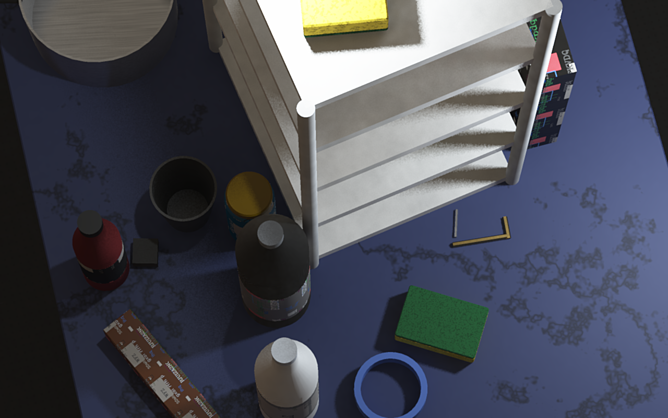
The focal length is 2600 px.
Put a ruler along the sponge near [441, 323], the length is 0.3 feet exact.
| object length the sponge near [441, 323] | 0.3 feet. |
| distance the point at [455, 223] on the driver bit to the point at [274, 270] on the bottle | 1 foot. |
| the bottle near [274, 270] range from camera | 8.8 feet. |
